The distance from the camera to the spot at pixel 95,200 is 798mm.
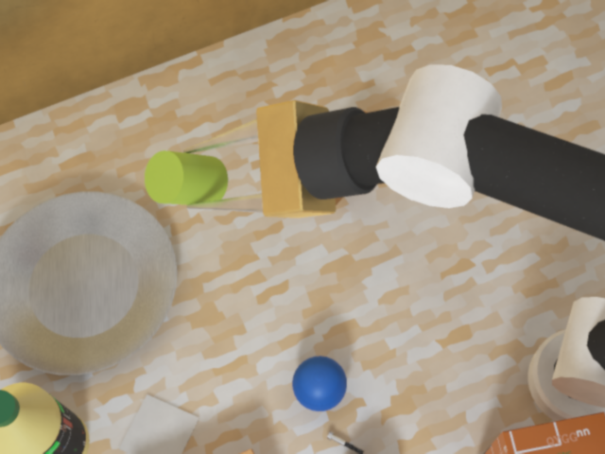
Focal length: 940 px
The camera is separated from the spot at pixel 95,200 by 798mm.
